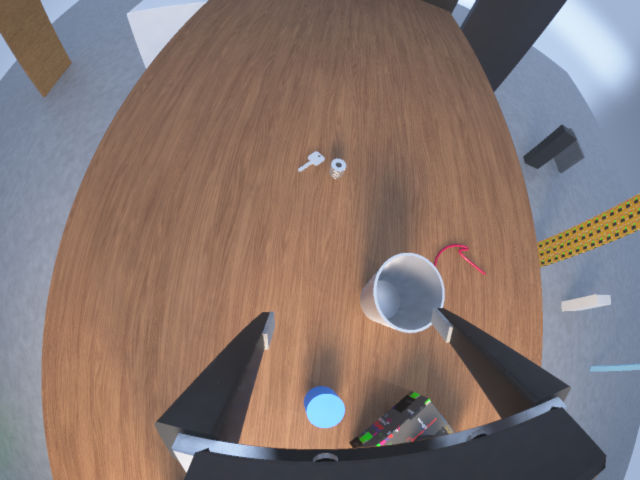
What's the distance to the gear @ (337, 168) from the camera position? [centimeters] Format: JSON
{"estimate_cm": 39.9}
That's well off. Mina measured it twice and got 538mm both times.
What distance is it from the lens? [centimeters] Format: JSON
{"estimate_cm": 53.8}
